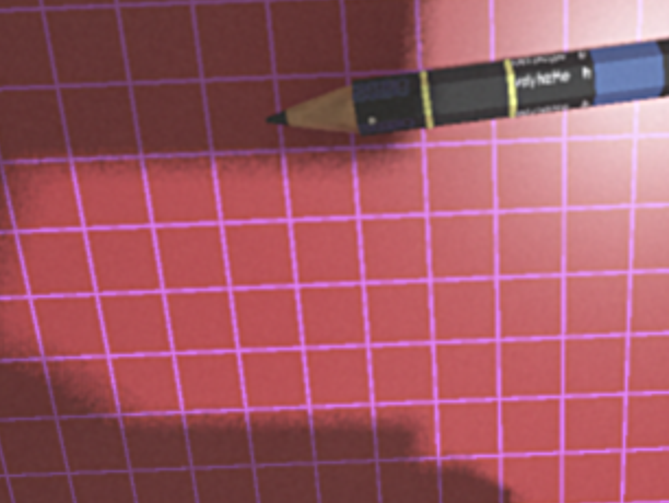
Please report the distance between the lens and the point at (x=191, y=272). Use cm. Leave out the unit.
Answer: 12.1
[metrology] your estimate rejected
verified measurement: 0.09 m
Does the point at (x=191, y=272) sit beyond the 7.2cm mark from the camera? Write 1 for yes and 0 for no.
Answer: 1
